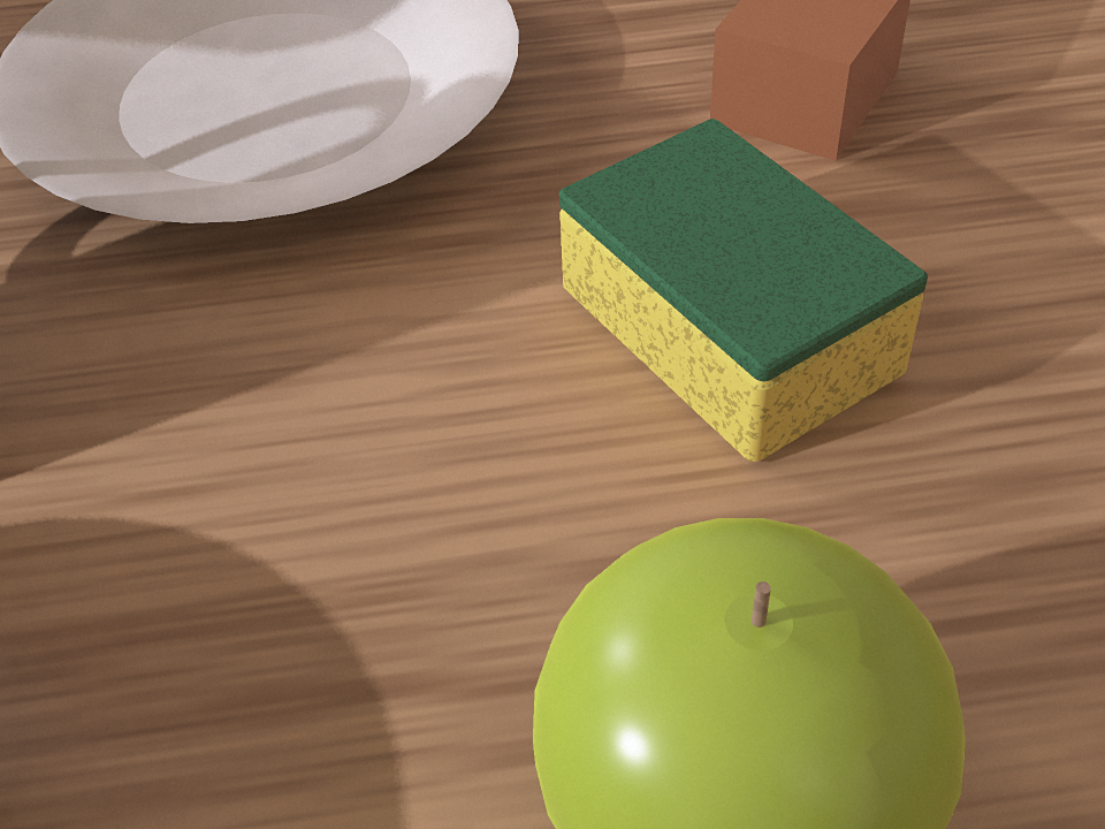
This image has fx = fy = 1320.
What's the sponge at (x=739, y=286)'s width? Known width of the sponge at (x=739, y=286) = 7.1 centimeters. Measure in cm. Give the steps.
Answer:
Real size = 7.1 cm, as given
No estimate is needed, so the answer is 7.1 cm.
